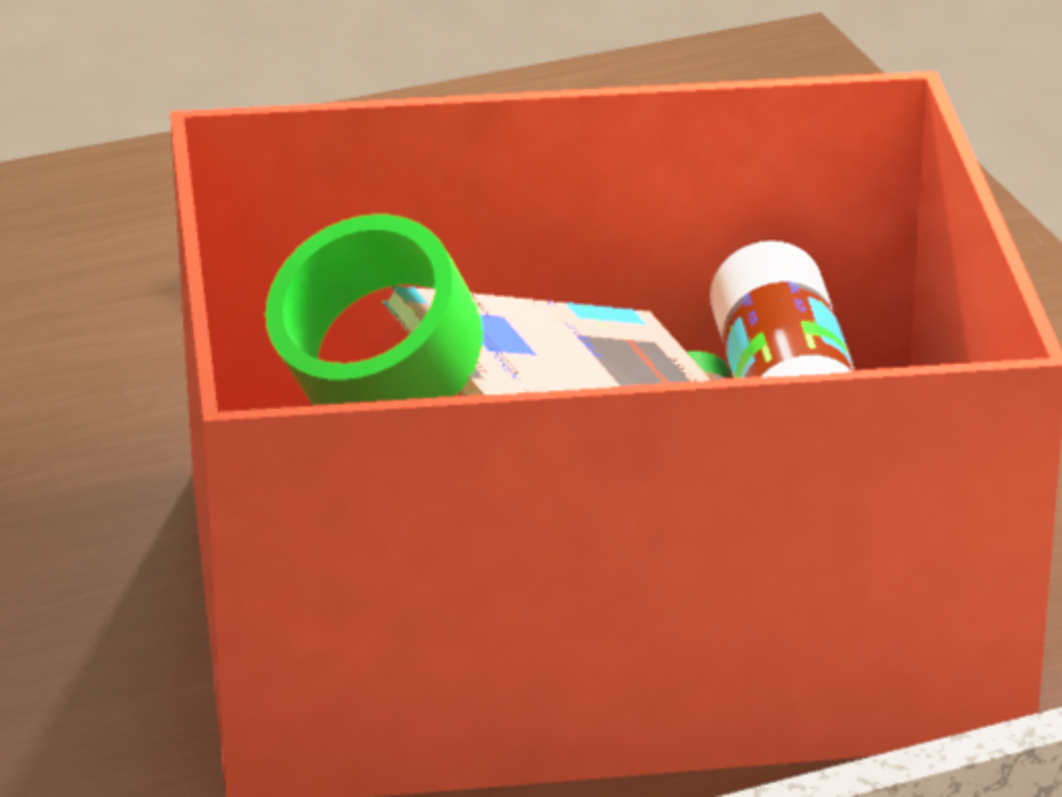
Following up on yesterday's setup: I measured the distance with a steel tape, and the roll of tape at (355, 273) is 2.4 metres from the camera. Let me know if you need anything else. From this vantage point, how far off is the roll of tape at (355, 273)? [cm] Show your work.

Distance from the camera ≈ 240.0 cm (given)
Answer: 240.0 cm
